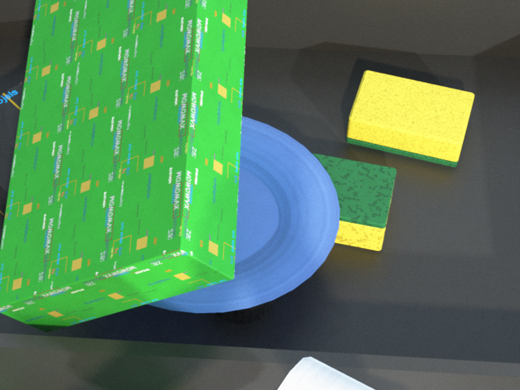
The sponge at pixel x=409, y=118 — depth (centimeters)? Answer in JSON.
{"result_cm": 104.3}

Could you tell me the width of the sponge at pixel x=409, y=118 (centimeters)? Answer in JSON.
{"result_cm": 6.9}

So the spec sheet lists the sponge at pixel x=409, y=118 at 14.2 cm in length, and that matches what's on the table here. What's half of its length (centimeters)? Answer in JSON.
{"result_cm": 7.1}

